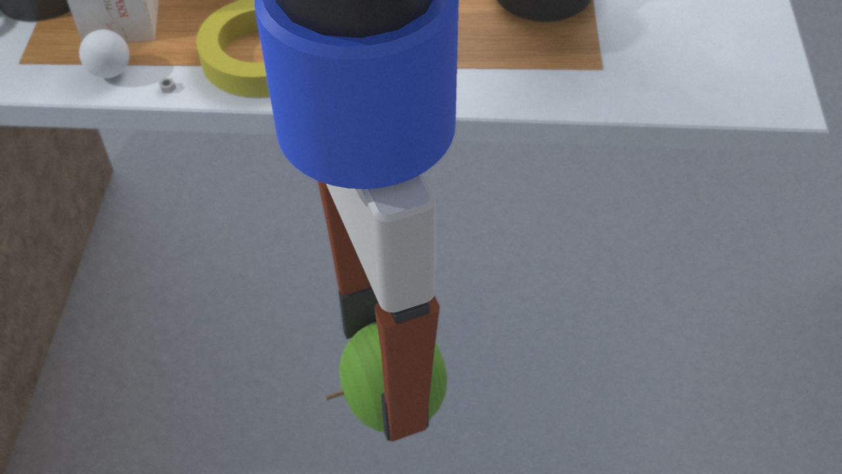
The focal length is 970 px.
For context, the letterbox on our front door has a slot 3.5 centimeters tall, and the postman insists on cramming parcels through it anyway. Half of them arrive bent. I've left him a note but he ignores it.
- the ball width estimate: 4 centimeters
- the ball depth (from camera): 86 centimeters
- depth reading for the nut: 88 centimeters
